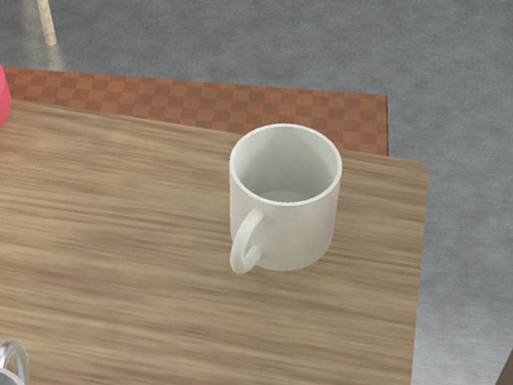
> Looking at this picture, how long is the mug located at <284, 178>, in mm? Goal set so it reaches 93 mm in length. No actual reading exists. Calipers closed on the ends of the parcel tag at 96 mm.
117 mm
